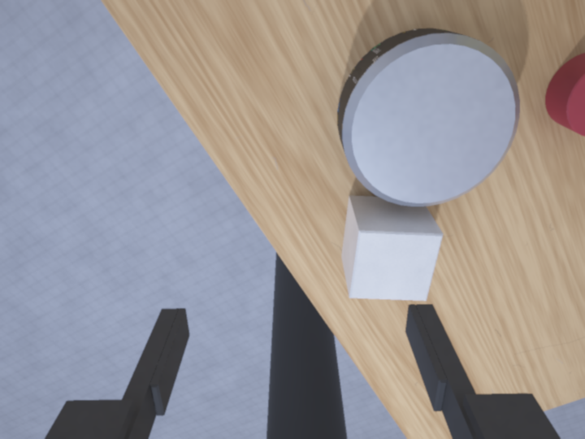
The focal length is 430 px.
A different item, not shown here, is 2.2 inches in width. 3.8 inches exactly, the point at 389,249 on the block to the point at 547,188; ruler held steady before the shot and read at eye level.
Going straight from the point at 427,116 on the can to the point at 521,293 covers 5.6 inches.
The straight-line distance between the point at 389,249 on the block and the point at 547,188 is 3.8 inches.
